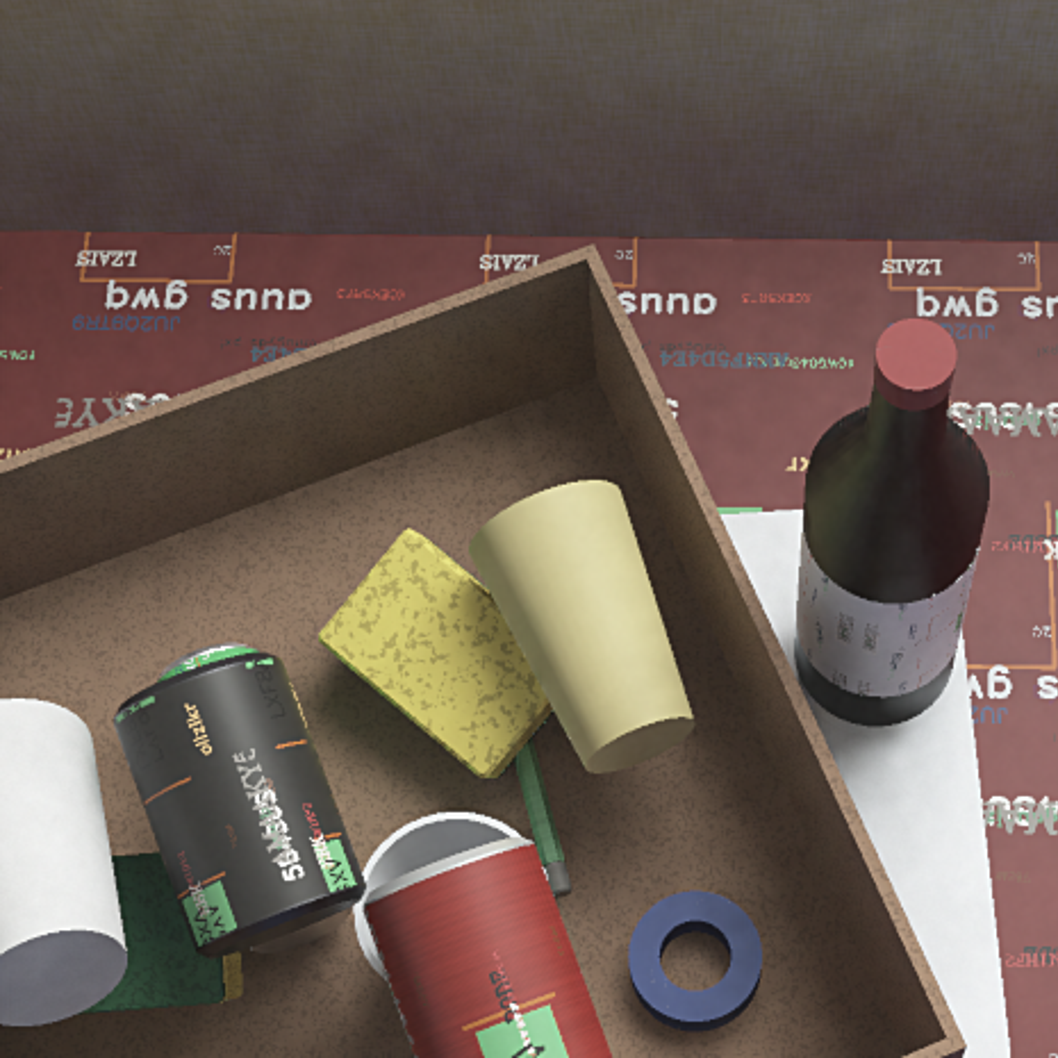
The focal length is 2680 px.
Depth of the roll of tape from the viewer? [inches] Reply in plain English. Maybe 47 inches.
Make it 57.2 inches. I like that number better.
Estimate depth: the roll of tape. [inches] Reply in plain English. It's about 47 inches away.
